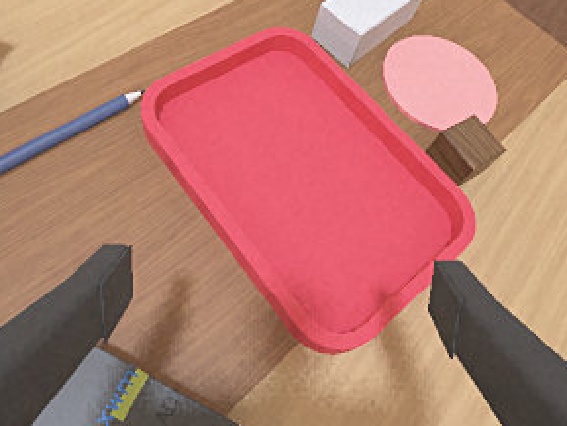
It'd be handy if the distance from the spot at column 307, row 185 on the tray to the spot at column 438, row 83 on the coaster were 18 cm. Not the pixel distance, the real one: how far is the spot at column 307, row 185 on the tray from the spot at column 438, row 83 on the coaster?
13.9 cm
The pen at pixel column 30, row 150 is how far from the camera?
26.4 cm
